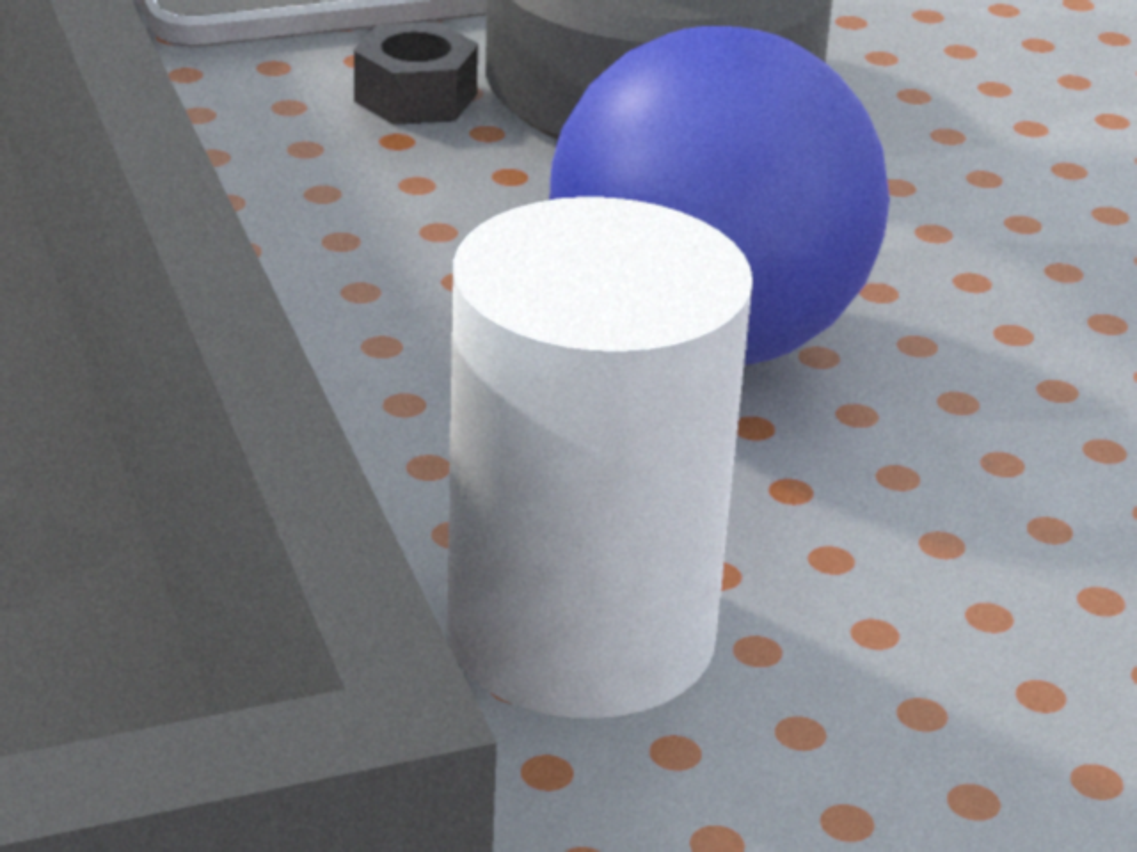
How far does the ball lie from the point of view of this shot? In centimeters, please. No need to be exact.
44 cm
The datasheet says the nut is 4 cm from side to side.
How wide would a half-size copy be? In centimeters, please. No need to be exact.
2 cm
